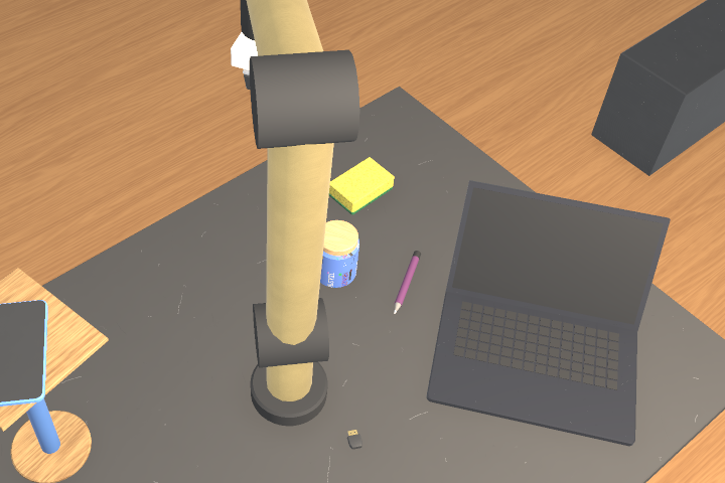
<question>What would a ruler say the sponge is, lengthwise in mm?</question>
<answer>113 millimeters</answer>
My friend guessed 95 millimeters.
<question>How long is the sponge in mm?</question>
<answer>113 millimeters</answer>
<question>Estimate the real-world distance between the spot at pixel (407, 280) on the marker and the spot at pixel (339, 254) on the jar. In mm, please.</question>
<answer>148 millimeters</answer>
